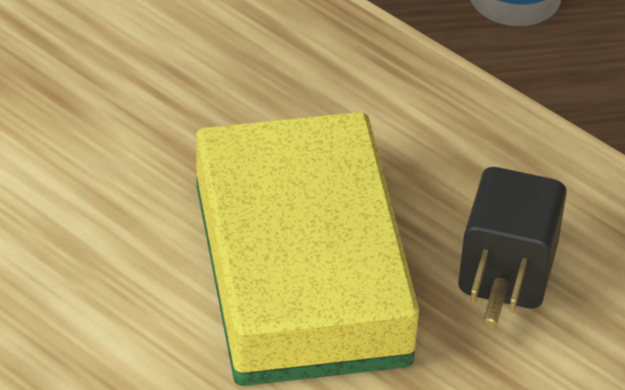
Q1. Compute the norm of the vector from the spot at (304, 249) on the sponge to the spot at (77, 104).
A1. About 12.3 centimeters

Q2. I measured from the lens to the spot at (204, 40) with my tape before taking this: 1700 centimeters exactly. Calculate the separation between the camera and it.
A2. That 1700 centimeters doesn't fit this picture. I'd estimate 90.3 centimeters.

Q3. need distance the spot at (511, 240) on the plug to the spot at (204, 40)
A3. About 16 centimeters

